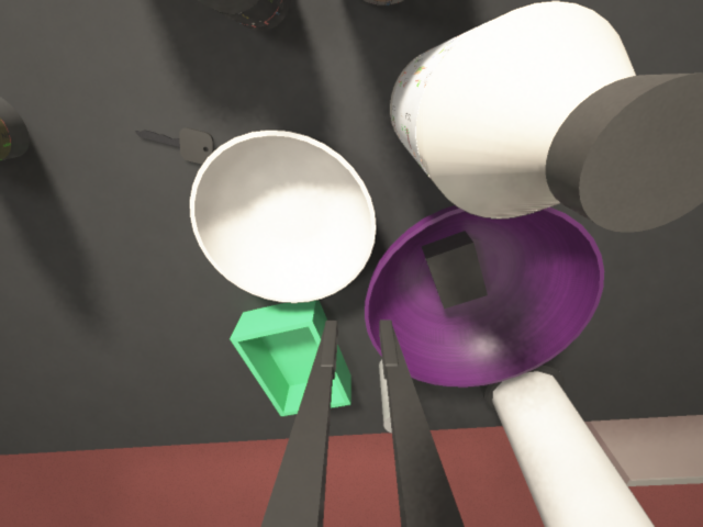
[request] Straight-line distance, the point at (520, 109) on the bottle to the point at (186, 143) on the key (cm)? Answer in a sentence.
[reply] The vector from the point at (520, 109) on the bottle to the point at (186, 143) on the key has a length of 23.9 cm.
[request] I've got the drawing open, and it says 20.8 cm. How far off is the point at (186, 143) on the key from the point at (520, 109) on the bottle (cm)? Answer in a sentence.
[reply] Measured in 3D, the distance from the point at (520, 109) on the bottle to the point at (186, 143) on the key is 20.8 cm.
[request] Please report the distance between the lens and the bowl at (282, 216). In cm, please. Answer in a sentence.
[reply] The distance from the camera to the bowl at (282, 216) is 23.2 cm.
